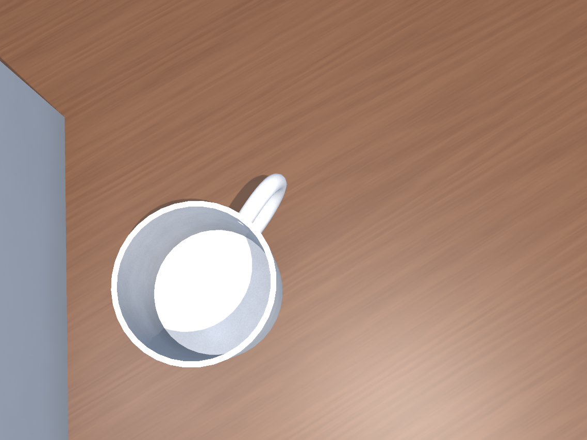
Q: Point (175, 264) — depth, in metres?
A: 0.378 meters
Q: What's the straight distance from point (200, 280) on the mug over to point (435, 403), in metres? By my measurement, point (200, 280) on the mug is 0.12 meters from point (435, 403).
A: 0.12 meters
